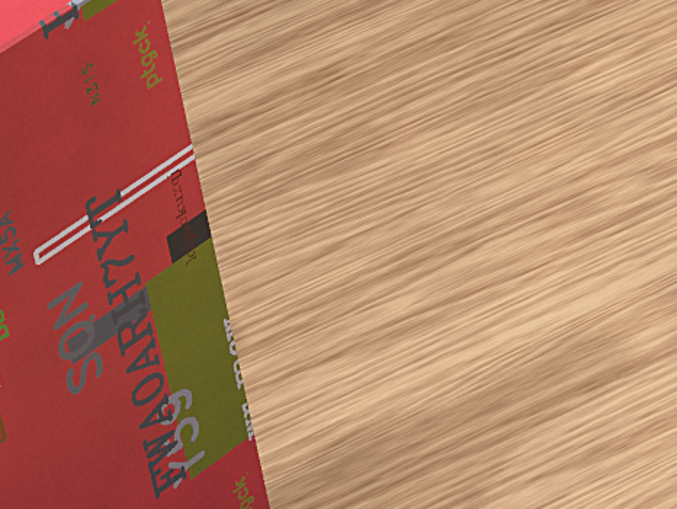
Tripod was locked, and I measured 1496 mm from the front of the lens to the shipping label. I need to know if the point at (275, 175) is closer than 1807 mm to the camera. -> yes
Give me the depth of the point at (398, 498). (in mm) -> 1185 mm
